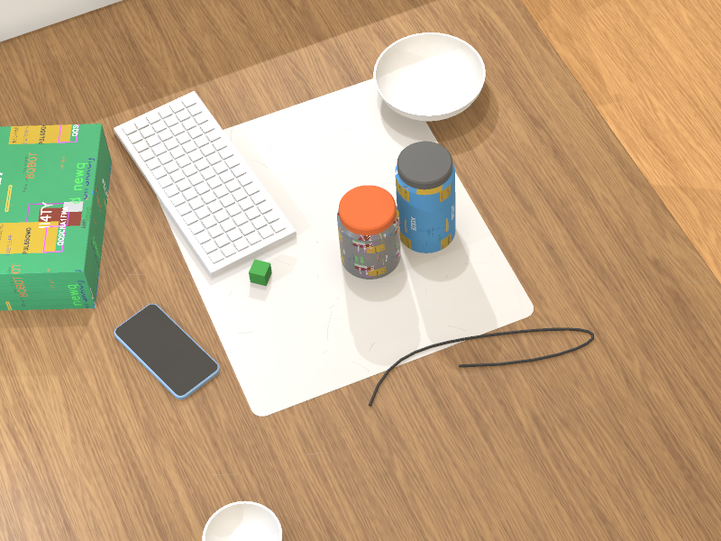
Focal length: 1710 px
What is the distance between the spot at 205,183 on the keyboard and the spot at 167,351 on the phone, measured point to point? roughly 0.9 feet
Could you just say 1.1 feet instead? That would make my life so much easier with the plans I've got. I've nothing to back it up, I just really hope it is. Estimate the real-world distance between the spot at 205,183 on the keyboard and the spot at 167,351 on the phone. roughly 0.9 feet
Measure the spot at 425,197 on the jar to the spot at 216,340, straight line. roughly 1.1 feet
